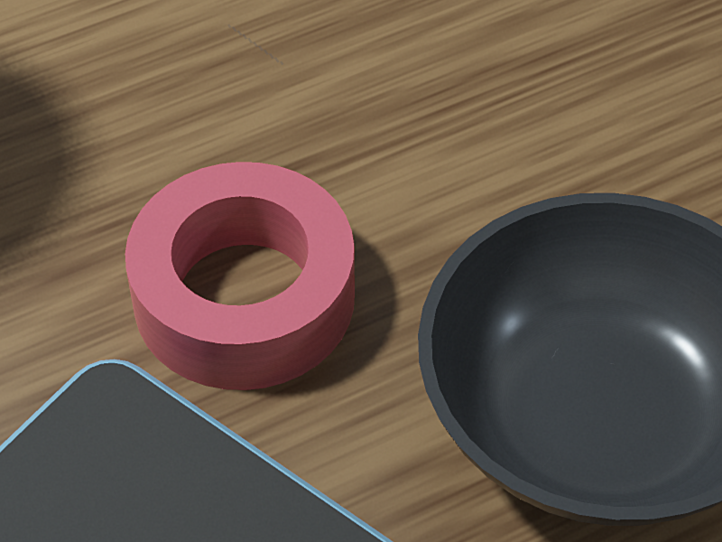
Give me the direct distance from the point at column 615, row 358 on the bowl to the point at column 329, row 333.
2.6 inches
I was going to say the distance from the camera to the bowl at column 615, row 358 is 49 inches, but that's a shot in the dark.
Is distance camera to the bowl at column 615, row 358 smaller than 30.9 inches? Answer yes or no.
Yes
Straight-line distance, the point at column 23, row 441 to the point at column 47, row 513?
0.8 inches
